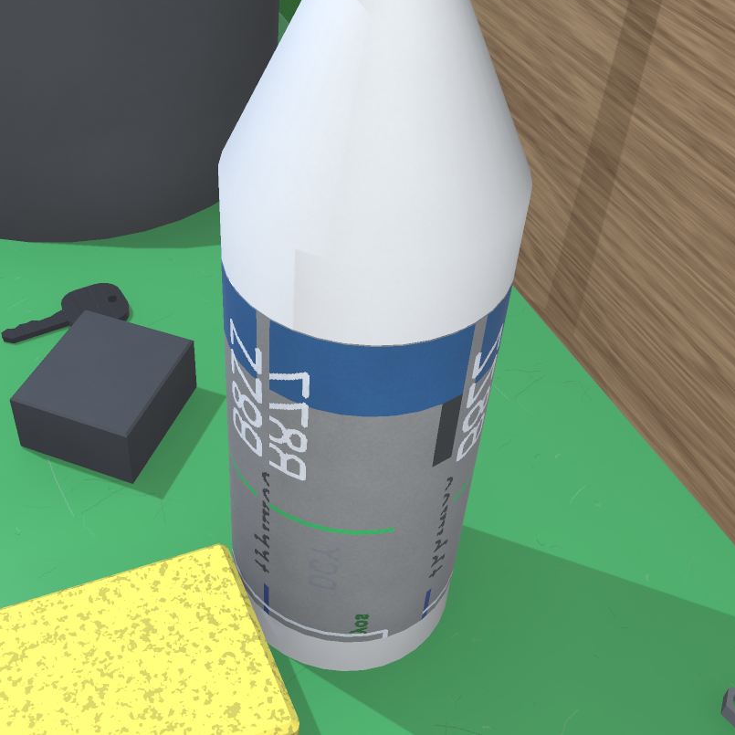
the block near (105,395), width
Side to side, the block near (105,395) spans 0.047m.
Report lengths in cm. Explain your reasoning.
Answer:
Physical size = 4.7 cm (from the question)
There's nothing to calculate: the width is 4.7 cm.
